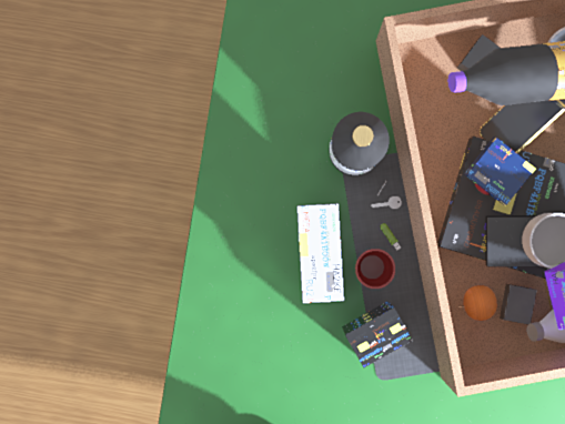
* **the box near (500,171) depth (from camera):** 1.9 m
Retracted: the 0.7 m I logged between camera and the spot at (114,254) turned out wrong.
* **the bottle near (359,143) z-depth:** 1.7 m
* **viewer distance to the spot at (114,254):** 2.7 m
